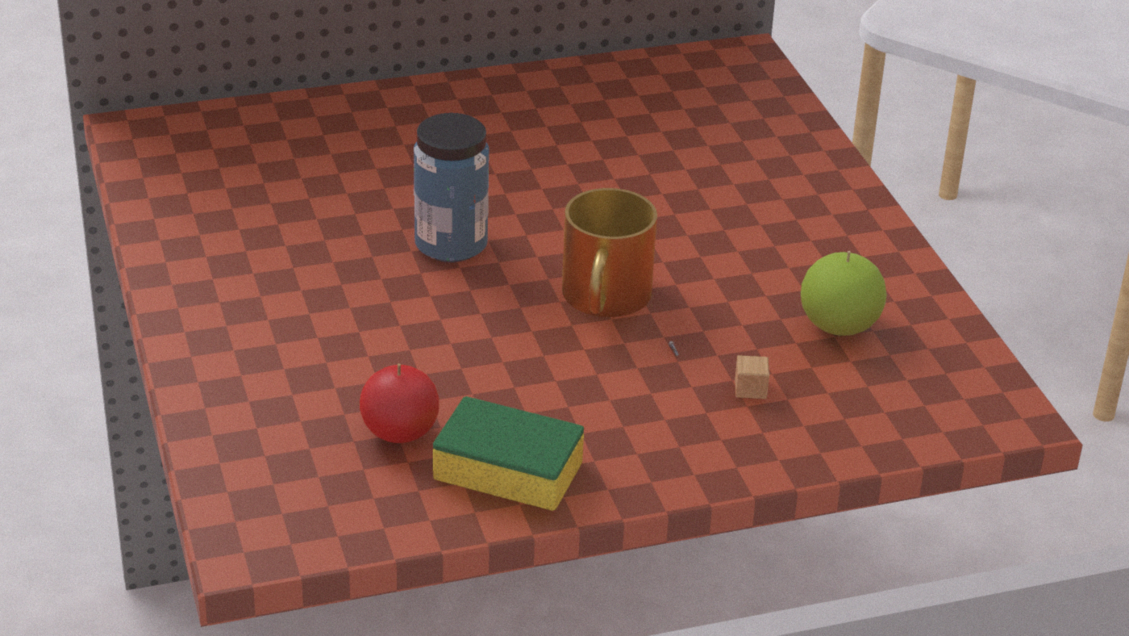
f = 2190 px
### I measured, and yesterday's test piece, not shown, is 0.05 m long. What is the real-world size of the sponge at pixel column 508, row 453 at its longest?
0.11 m

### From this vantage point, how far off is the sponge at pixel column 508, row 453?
1.69 m

